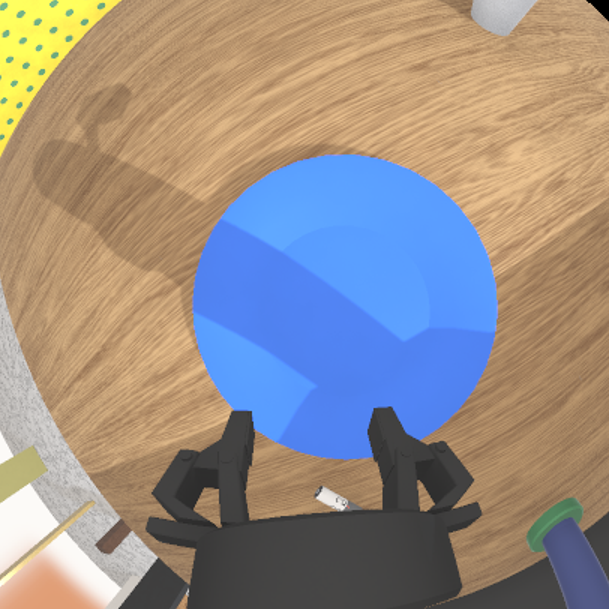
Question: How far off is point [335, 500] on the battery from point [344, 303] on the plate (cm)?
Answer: 18.1 centimeters

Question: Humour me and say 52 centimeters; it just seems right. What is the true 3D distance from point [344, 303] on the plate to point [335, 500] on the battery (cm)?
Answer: 18.1 centimeters

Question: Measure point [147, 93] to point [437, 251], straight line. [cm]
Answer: 33.1 centimeters

